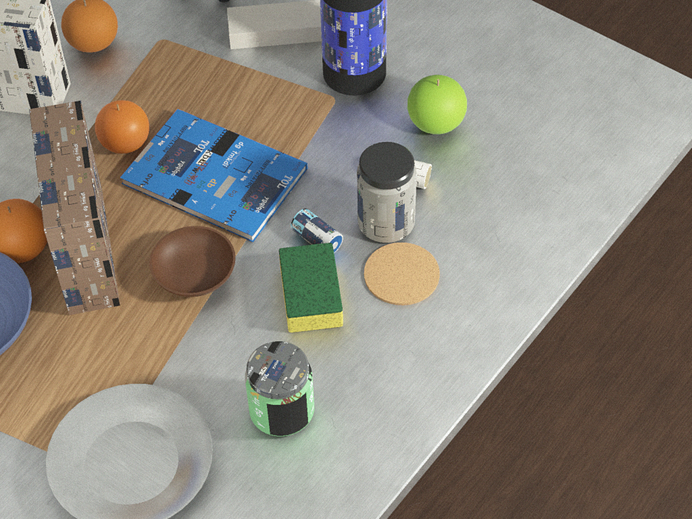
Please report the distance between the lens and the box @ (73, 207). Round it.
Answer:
167 centimeters
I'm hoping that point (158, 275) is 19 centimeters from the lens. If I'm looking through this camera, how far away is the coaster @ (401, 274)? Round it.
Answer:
182 centimeters
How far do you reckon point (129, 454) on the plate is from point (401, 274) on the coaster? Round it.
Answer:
41 centimeters
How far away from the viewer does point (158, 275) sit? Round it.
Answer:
181 centimeters
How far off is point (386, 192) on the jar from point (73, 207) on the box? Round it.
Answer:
37 centimeters
